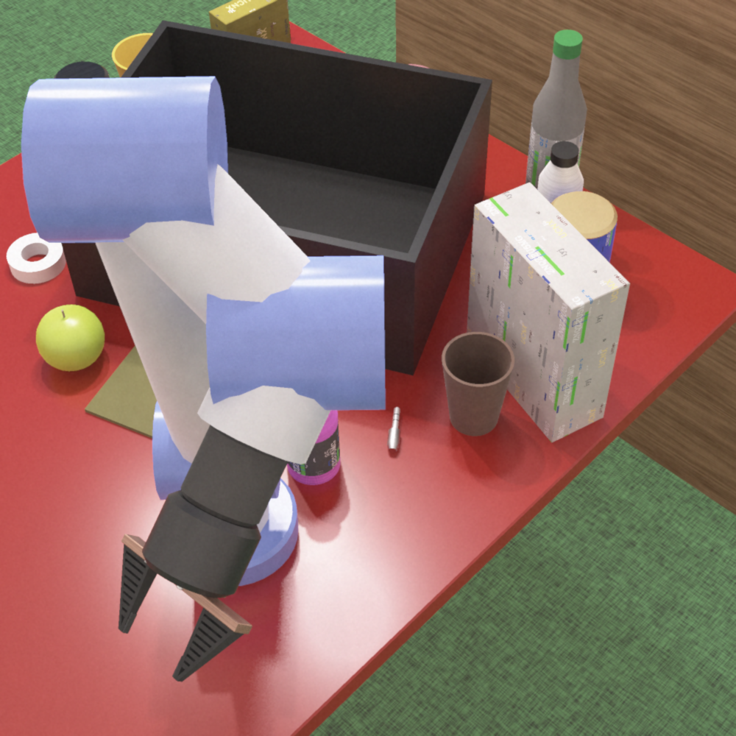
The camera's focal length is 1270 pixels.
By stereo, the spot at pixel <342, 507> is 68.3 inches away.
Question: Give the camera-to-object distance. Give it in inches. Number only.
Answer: 68.3

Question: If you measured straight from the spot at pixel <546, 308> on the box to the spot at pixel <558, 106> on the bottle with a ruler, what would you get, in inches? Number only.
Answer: 17.4

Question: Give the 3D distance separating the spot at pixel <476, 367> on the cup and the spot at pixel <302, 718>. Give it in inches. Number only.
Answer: 21.9

